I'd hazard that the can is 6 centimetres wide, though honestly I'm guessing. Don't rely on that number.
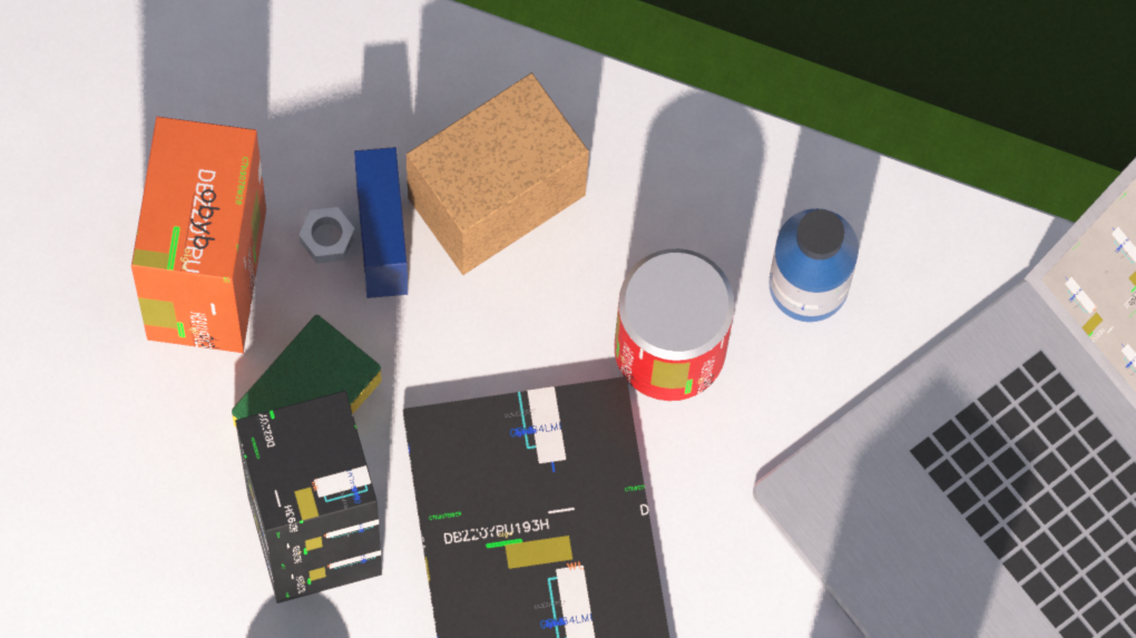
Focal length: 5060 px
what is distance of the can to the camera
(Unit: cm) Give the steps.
Real size ≈ 7.2 cm
Opposite edges: (617, 316), (729, 333)
Size in the image = √((729 − 617)² + (333 − 316)²) = 113 px
Distance from the camera = focal length × real size ÷ size in the image = 5060 × 7.2 ÷ 113 = 322.4 cm
